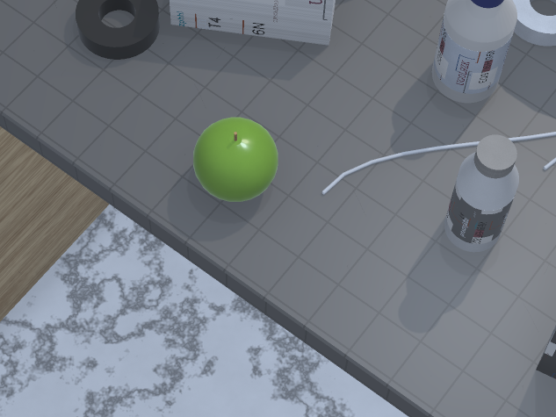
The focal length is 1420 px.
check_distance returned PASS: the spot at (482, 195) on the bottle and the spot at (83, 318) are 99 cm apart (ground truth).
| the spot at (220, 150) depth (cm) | 111.1 |
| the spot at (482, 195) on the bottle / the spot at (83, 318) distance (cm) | 99 |
